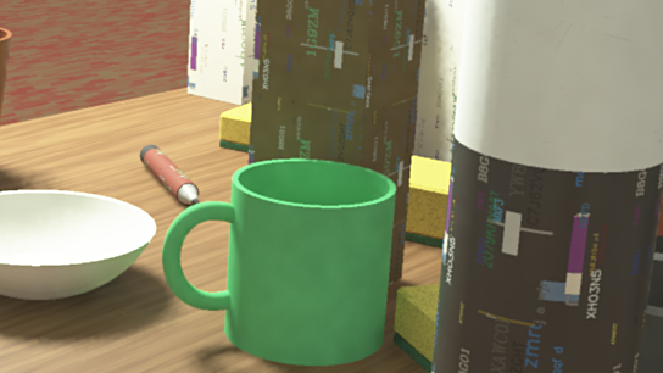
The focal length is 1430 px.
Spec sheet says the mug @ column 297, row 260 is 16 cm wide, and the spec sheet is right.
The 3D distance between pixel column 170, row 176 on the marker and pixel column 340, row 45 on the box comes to 34.4 cm.
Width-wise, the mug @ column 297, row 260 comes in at 16 cm.
